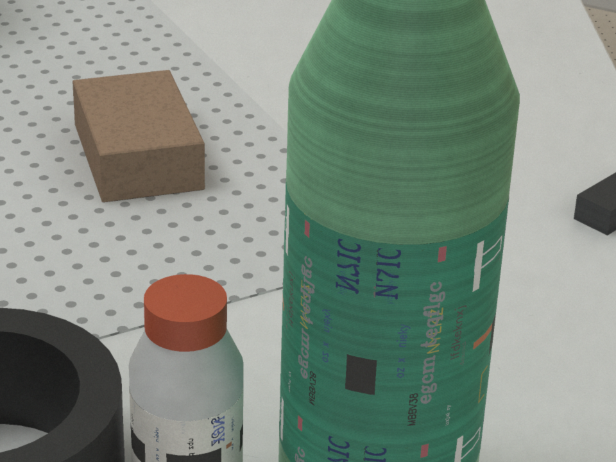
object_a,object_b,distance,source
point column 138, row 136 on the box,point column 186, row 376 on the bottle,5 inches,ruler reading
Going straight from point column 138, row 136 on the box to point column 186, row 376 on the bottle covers 5 inches.
